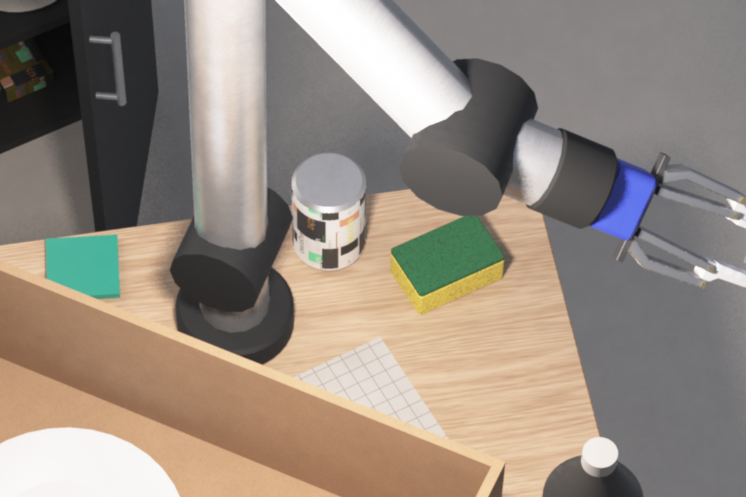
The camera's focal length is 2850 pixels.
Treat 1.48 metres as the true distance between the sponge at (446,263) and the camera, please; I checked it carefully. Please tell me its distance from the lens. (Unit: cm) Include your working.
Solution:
Depth ≈ 148.0 cm, as given
There's nothing to calculate: the depth is 148.0 cm.
